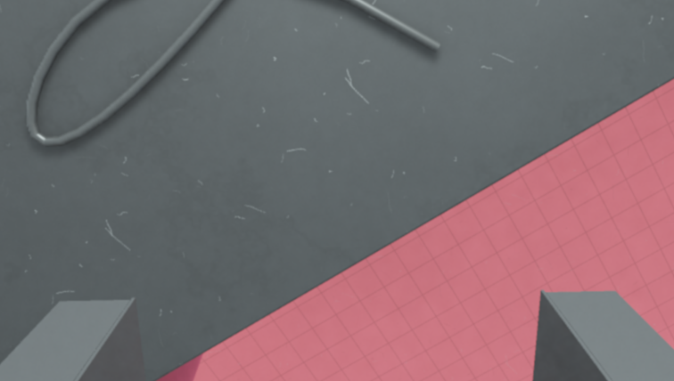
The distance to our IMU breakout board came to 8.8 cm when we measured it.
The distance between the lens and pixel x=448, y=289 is 109.9 cm.
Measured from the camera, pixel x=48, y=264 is 37.7 cm away.
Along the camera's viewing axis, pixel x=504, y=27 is 34.6 cm out.
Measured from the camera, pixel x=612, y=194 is 105.8 cm away.
